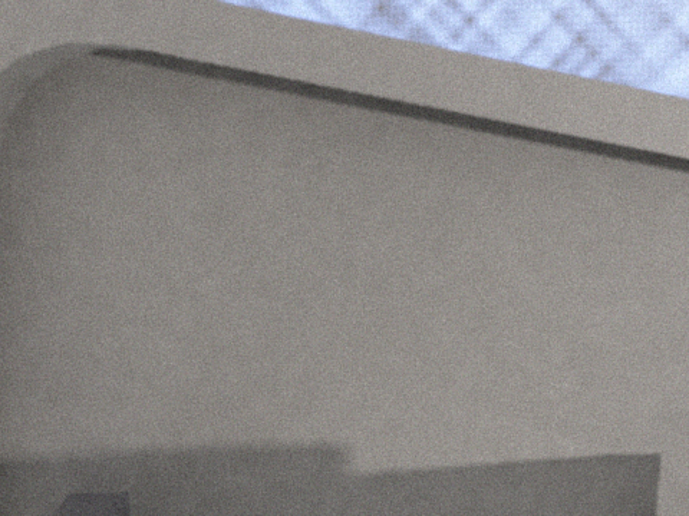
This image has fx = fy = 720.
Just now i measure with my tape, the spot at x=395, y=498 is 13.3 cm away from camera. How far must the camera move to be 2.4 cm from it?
10.9 cm

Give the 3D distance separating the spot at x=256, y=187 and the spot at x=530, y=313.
5.2 cm

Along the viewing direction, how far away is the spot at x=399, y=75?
10.1 cm

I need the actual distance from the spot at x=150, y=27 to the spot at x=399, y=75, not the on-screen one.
3.5 cm

